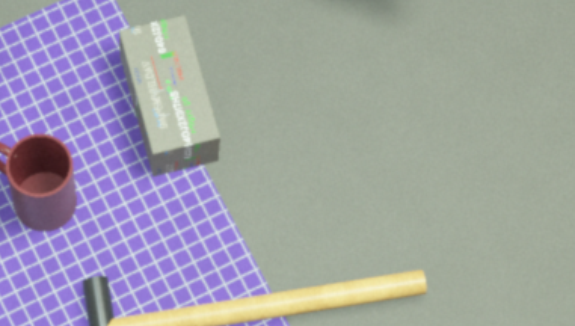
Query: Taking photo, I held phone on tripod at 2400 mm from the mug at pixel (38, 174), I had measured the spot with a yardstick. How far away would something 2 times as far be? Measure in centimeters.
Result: Going by the figure you gave, it's 480 cm.
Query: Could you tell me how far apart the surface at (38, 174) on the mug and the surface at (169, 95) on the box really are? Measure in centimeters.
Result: It comes to 18 cm.
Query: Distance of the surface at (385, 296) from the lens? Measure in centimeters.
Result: That's 236 cm.
